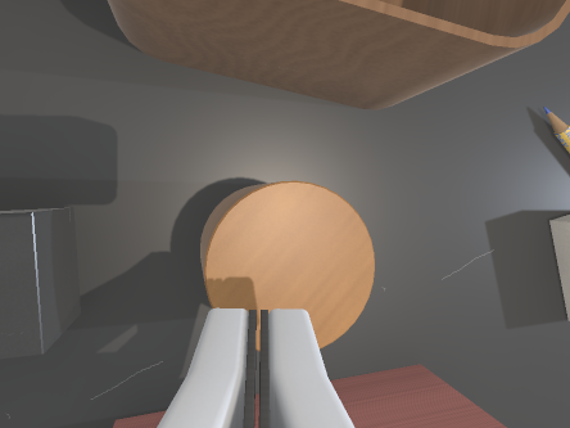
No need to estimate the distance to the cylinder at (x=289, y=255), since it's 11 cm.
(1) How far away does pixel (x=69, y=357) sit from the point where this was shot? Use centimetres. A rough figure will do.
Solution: Roughly 14 cm
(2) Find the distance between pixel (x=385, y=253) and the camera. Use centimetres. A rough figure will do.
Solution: Roughly 16 cm
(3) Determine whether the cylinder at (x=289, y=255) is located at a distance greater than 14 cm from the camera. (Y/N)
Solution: N
